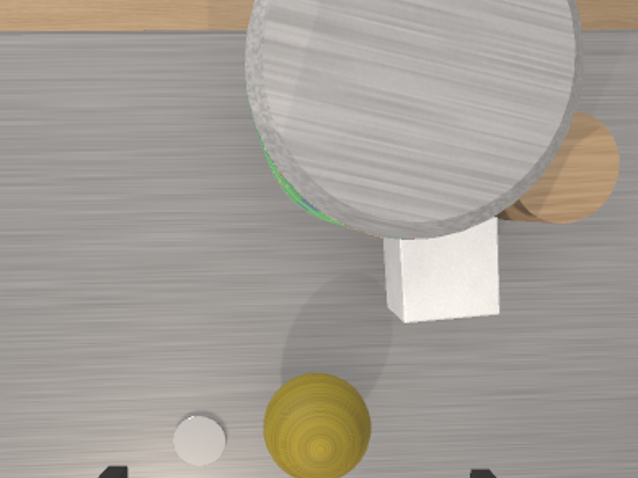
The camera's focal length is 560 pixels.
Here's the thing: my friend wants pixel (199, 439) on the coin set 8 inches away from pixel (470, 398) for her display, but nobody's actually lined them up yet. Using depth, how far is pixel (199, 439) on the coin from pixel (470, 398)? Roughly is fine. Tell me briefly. Straight line: 5 inches.
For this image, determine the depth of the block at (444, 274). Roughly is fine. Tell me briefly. Estimated at 8 inches.
